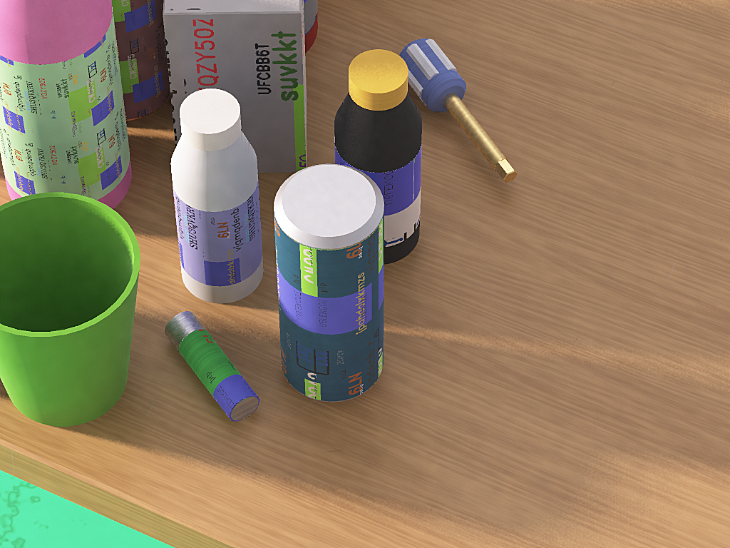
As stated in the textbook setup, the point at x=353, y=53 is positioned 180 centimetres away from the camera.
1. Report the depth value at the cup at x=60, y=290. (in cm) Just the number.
161.6
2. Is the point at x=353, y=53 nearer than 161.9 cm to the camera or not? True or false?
false
